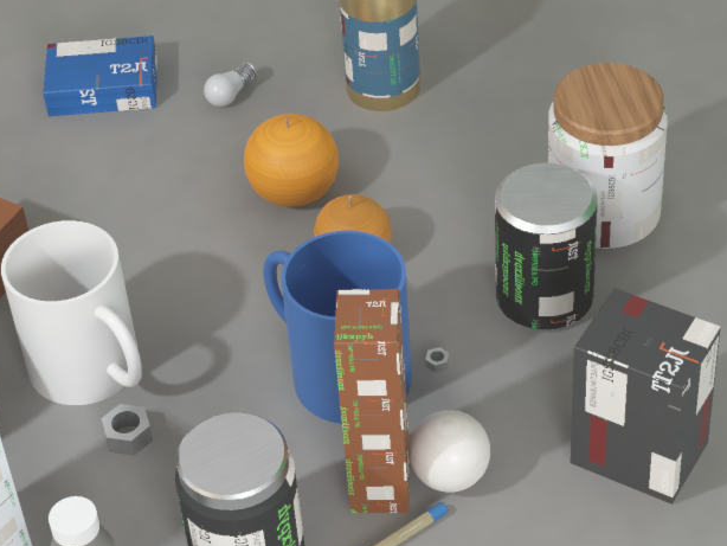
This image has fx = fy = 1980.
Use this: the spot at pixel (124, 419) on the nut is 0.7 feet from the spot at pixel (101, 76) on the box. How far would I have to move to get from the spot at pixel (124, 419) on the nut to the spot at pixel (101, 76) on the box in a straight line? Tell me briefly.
Straight line: 0.7 feet.
